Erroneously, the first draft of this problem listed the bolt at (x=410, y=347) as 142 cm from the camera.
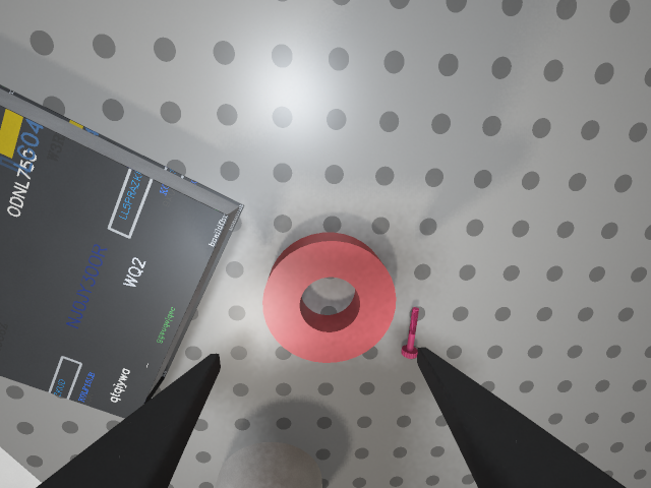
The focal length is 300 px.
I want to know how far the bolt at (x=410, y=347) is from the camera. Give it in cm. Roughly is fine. ~18 cm
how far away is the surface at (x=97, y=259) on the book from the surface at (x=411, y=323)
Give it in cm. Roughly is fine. ~16 cm
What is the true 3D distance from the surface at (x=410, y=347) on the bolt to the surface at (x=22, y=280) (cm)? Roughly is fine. ~20 cm
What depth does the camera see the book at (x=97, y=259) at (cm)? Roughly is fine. ~13 cm
